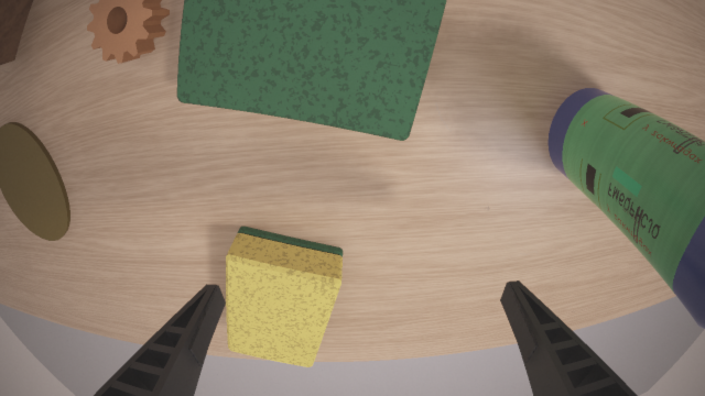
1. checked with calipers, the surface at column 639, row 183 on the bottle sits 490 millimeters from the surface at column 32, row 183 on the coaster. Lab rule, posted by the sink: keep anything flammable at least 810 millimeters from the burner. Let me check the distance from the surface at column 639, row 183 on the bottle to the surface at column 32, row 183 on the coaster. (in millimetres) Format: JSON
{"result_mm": 490}
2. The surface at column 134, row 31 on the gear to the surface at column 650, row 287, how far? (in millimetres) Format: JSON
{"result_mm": 616}
